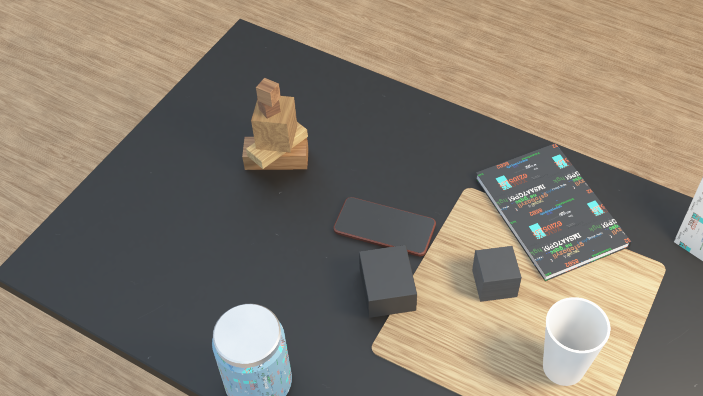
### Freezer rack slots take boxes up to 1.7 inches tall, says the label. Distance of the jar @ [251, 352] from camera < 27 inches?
no

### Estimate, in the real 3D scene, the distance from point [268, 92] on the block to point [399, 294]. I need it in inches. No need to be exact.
13 inches

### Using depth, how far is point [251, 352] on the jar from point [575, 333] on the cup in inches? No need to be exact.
17 inches

